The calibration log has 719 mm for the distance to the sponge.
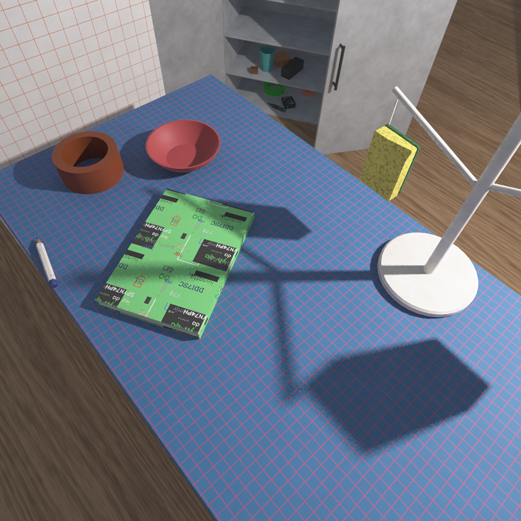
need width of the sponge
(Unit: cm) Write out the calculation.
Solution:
Depth = 71.9 cm (your figure)
Endpoints: (367, 153), (409, 172)
Apparent span = √((409 − 367)² + (172 − 153)²) = 46 px
Focal length ≈ 420 px
Actual span = depth × apparent span / focal length = 71.9 × 46 / 420 = 7.9 cm
